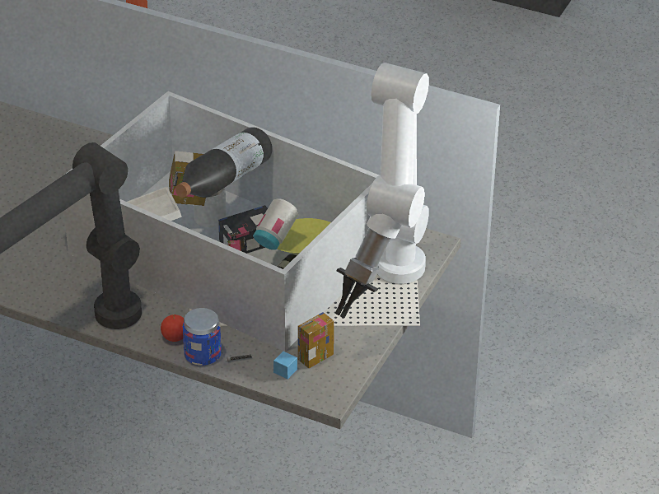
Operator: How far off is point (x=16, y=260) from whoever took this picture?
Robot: 451cm.
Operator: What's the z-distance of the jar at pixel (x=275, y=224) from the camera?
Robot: 434cm.
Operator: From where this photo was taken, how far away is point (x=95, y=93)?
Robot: 505cm.
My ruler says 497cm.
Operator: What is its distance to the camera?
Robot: 497cm.
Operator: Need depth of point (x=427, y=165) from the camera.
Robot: 463cm.
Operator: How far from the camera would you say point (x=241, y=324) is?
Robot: 424cm.
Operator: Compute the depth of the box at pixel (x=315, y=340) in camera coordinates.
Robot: 413cm.
